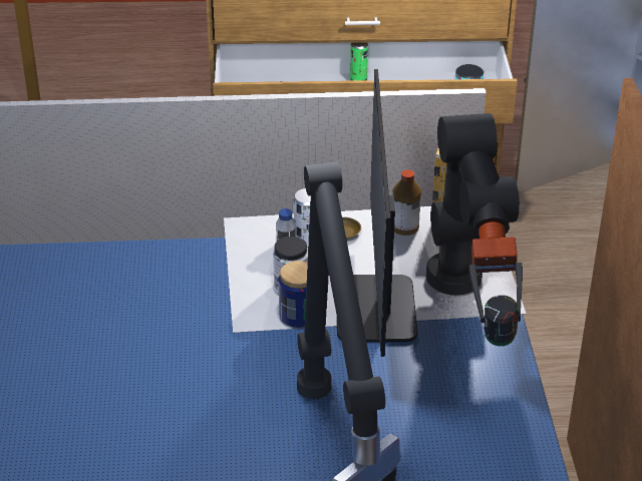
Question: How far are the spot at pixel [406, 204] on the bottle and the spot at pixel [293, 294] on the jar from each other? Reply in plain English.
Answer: It comes to 1.4 ft.

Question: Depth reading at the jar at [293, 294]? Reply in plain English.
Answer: Looks like 9.3 ft.

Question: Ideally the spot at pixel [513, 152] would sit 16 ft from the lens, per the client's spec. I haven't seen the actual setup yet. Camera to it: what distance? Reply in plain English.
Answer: The spot at pixel [513, 152] sits about 15.6 ft away.

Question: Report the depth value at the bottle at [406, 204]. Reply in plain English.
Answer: 10.2 ft from the camera.

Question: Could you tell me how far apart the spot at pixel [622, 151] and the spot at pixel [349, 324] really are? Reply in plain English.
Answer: 3.4 ft

